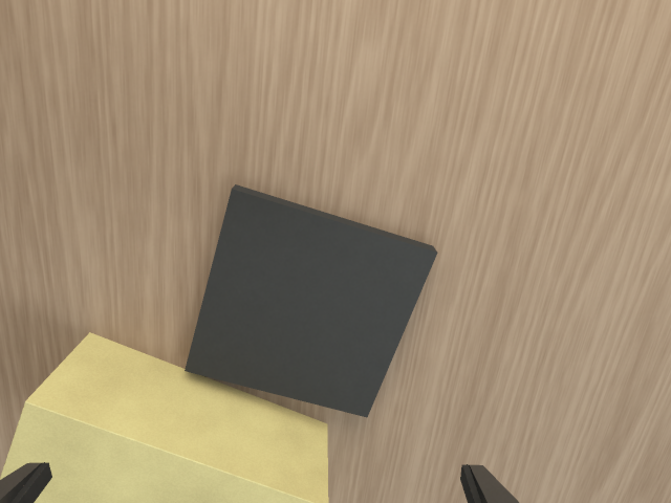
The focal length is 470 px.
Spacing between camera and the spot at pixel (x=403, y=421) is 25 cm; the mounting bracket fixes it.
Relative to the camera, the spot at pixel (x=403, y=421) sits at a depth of 25 cm.
